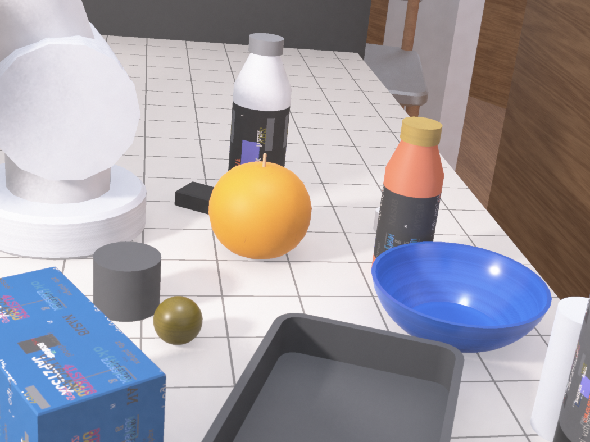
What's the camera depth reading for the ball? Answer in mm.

560 mm.

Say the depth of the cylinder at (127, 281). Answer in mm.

583 mm.

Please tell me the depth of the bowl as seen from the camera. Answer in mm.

670 mm.

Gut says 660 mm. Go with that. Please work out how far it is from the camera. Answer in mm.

670 mm.

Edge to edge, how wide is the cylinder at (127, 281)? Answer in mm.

43 mm.

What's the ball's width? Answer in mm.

31 mm.

